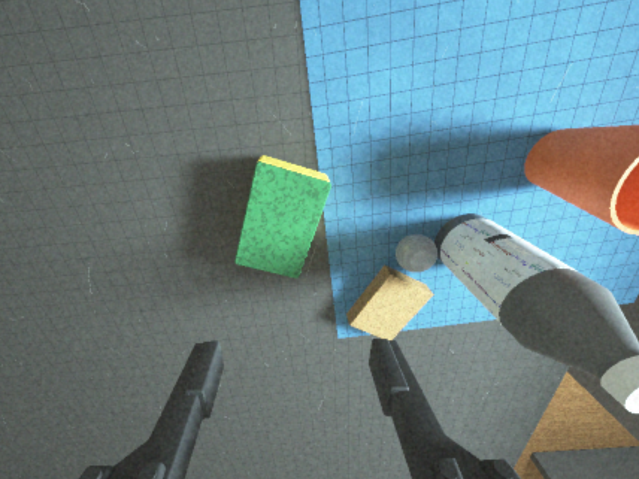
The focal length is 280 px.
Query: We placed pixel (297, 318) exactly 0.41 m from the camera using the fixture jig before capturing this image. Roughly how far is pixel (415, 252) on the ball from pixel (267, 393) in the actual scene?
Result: It comes to 0.366 m.
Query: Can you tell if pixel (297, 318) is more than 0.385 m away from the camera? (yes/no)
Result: yes
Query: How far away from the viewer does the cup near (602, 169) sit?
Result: 0.25 m from the camera.
